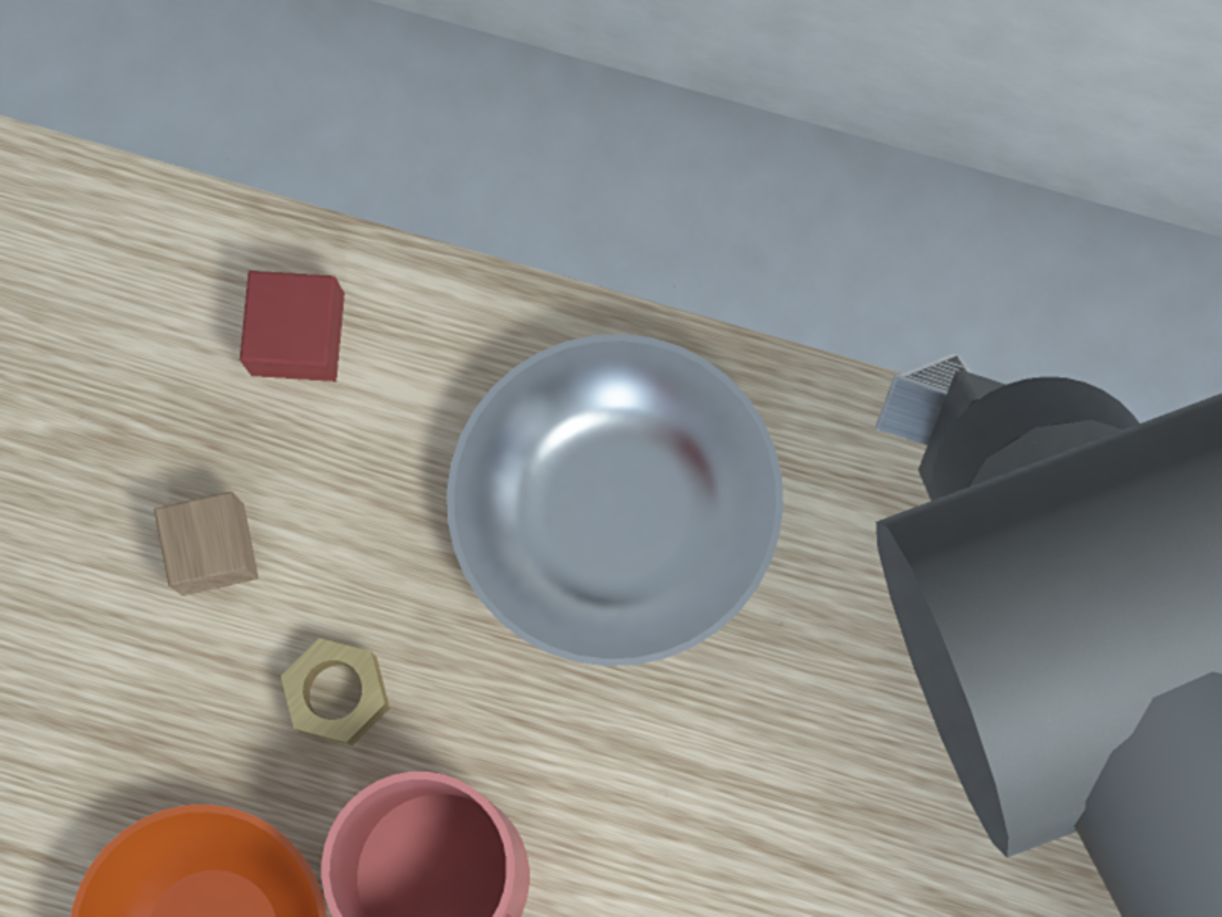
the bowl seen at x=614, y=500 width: 5.4 inches
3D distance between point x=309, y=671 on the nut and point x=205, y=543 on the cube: 2.7 inches
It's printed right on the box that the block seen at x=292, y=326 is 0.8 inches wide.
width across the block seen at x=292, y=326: 0.8 inches
